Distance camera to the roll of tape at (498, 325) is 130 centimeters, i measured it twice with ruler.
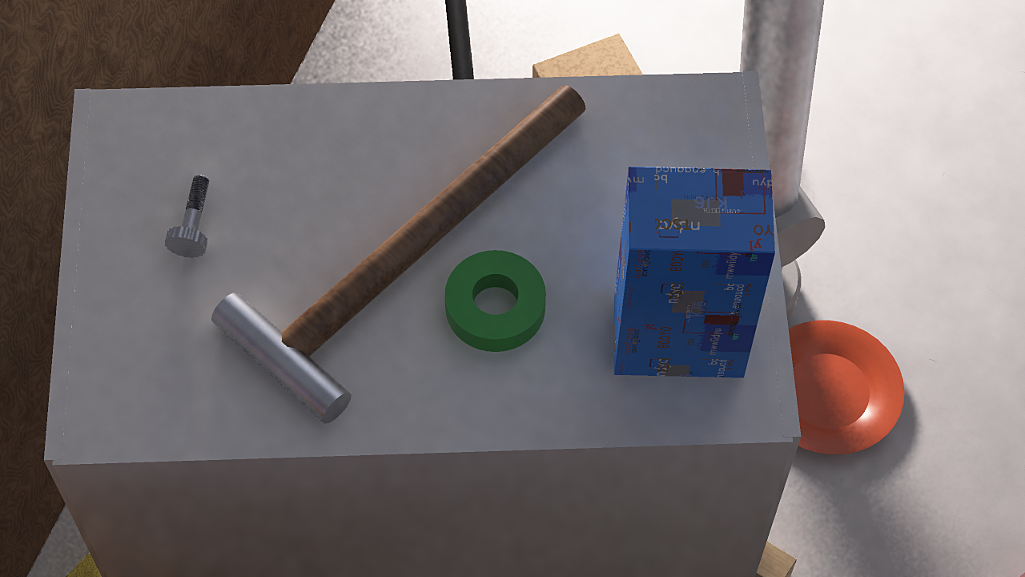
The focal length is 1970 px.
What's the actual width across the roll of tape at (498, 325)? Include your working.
Distance from the camera = 130.0 cm (as stated)
Edges: (445, 300), (545, 300)
Size in pixels = 545 - 445 = 100 px
Real size = distance from the camera · size in pixels / focal length = 130.0 · 100 / 1970 = 6.6 cm
